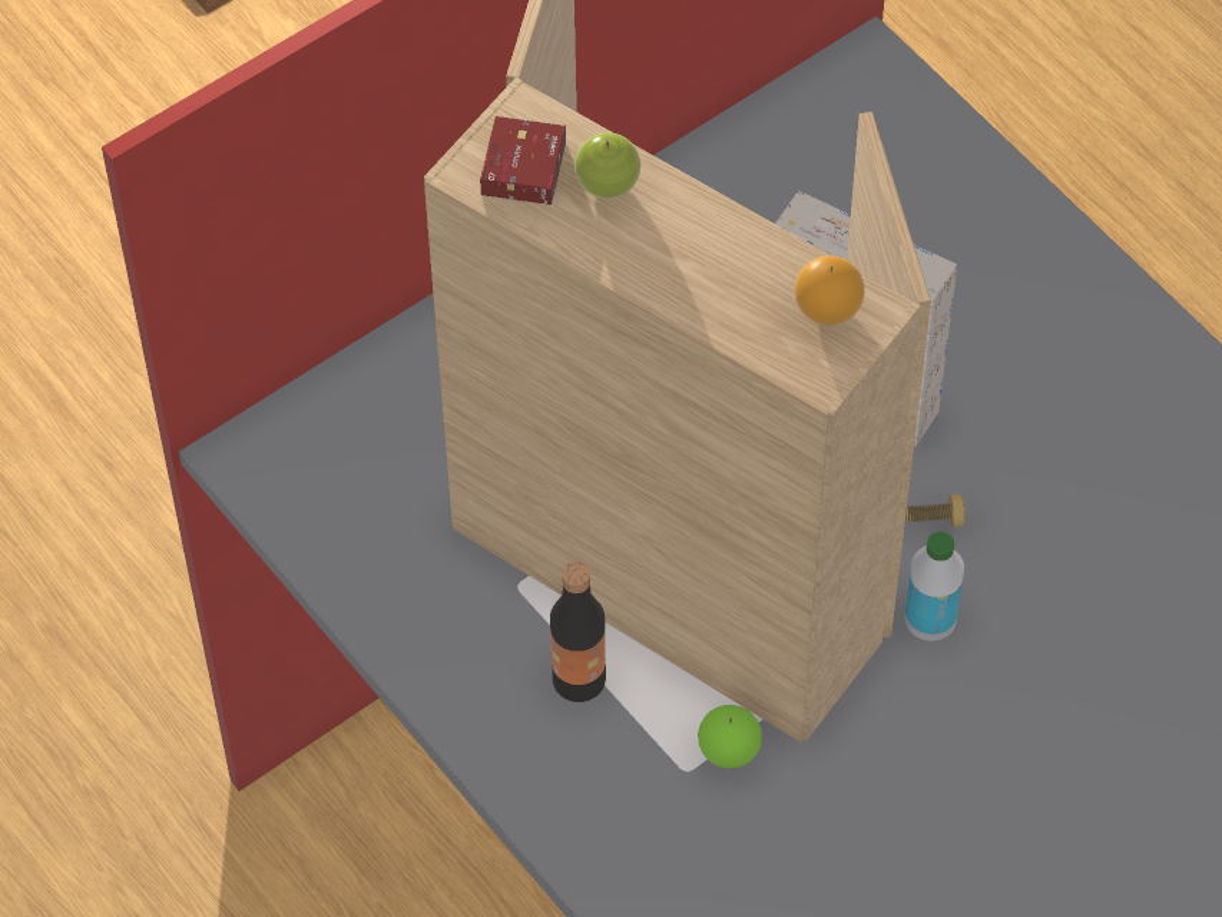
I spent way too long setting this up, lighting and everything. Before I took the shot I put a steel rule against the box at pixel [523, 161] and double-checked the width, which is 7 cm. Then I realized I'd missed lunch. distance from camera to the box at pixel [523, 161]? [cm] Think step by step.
True size = 7.0 cm (as stated)
Endpoints: (486, 155), (558, 165)
Apparent size = √((558 − 486)² + (165 − 155)²) = 73 px
Focal length ≈ 3620 px
Distance = focal length × true size / apparent size = 3620 × 7.0 / 73 = 347.1 cm
